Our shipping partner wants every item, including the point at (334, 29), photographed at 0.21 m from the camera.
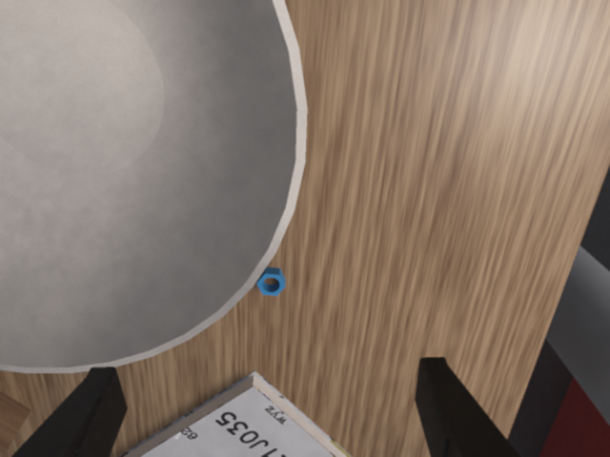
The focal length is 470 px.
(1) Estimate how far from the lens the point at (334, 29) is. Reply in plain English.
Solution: The z-distance from the camera to the point at (334, 29) is 0.19 m.
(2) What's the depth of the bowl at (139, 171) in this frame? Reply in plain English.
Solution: The scene depth at the bowl at (139, 171) is 0.21 m.
